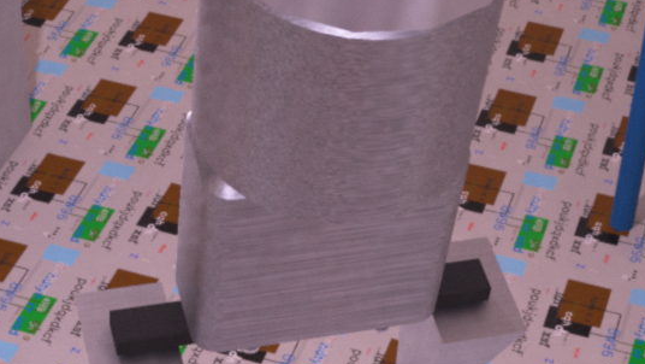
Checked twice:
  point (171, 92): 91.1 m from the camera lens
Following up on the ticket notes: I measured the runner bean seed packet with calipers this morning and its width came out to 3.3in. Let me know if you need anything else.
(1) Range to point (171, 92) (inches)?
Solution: Roughly 91.1in. The 91.1 m figure must have the wrong number or unit.
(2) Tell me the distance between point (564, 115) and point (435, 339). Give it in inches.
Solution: 73.1in
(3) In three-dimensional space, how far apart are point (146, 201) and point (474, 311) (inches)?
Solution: 66.6in
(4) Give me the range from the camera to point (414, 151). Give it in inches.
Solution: 15in
